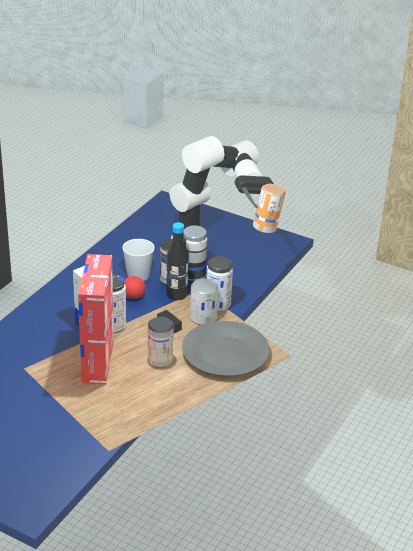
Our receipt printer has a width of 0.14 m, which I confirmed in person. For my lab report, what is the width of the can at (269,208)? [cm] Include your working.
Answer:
Depth ≈ 288.4 cm
Opposite edges: (257, 205), (280, 211)
Span in pixels = √((280 - 257)² + (211 - 205)²) = 24 px
Focal length ≈ 1070 px
Actual span = depth × span in pixels / focal length = 288.4 × 24 / 1070 = 6.5 cm
